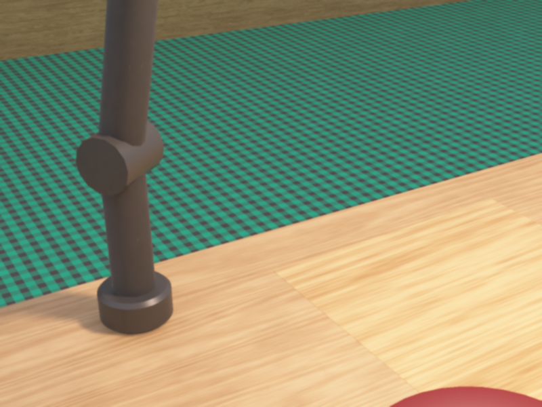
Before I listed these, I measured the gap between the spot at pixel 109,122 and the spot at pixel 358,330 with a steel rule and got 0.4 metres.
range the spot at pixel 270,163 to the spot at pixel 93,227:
0.8 metres
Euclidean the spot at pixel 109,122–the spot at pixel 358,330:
0.4 metres
